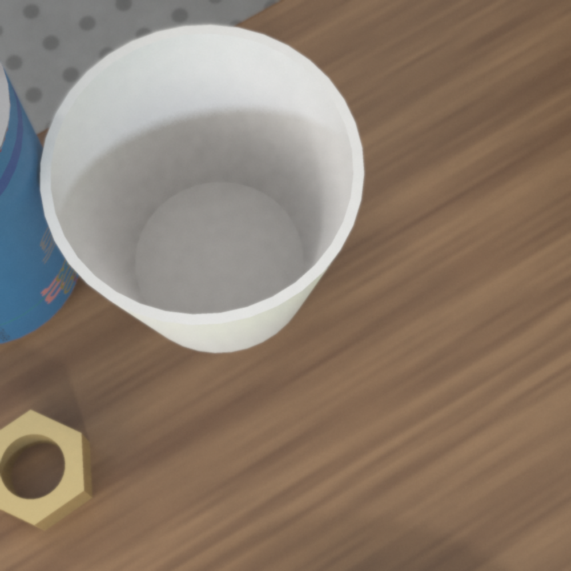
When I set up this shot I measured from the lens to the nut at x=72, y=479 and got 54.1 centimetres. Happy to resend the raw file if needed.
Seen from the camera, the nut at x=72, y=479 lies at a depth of 54.1 centimetres.
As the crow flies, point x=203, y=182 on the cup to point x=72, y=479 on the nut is 15.9 centimetres.
